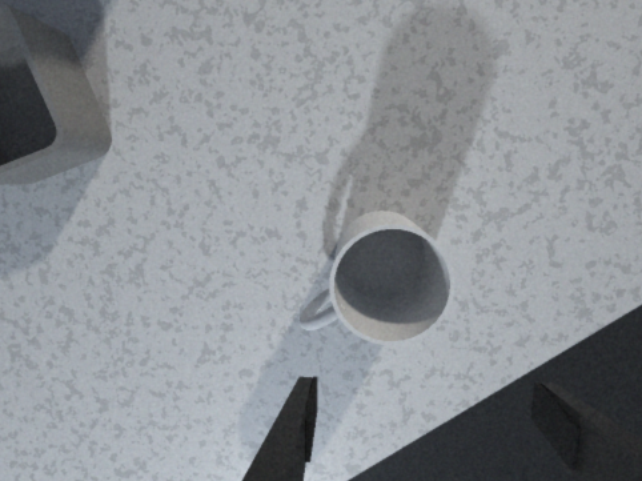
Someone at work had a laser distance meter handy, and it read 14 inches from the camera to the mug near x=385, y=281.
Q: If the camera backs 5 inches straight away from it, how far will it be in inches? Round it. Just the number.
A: 19
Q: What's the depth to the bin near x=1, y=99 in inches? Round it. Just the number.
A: 14
